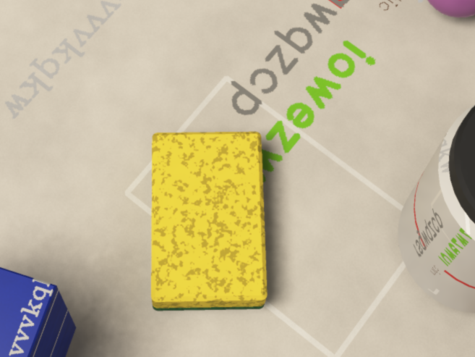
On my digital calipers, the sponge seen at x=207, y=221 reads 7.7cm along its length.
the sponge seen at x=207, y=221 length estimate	7.7cm
